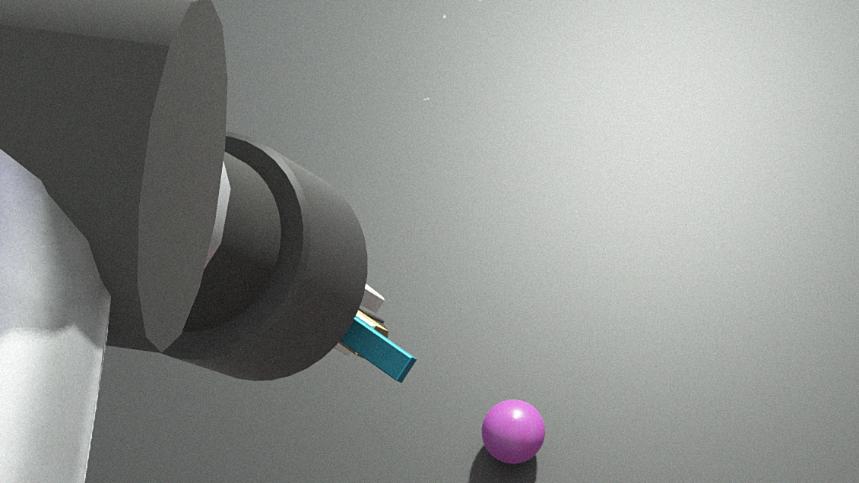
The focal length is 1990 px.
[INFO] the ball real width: 2.8 cm.
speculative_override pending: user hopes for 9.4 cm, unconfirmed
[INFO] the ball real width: 2.8 cm.
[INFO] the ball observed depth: 87.2 cm.
